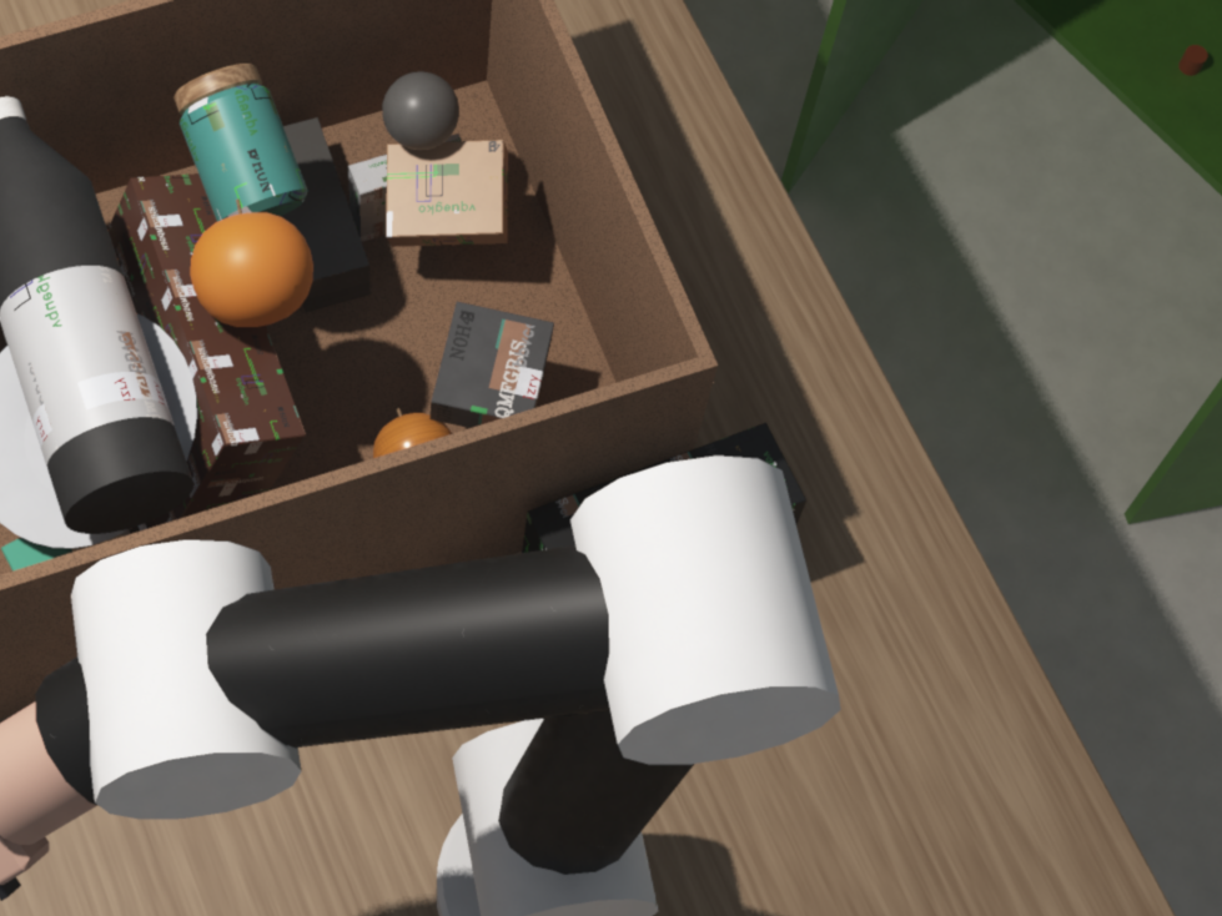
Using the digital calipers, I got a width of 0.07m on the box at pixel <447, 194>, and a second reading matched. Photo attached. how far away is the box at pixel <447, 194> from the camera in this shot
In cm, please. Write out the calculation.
Physical size ~ 7.0 cm (from the question)
Endpoints: (387, 195), (507, 191)
Size in the image = sqrt((507 - 387)**2 + (195 - 191)**2) = 120 px
Focal length ~ 2360 px
Distance = focal length * physical size / size in the image = 2360 * 7.0 / 120 = 137.7 cm
